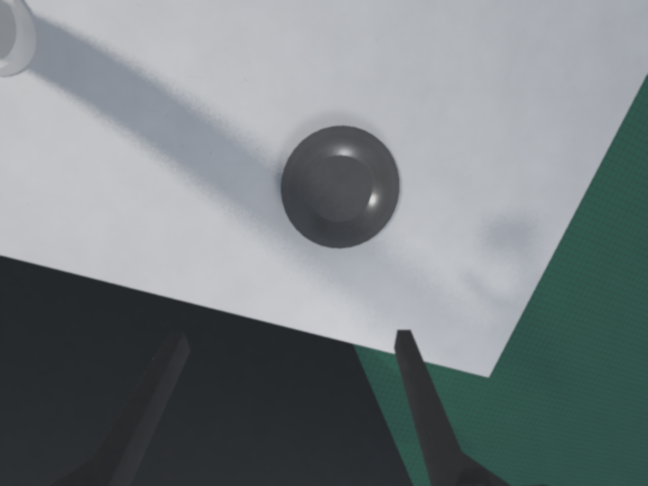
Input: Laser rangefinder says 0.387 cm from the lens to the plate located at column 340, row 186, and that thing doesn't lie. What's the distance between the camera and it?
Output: About 0.387 metres, going by the photo. Is 0.387 cm a typo?
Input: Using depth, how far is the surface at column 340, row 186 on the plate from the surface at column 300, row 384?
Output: around 0.604 metres
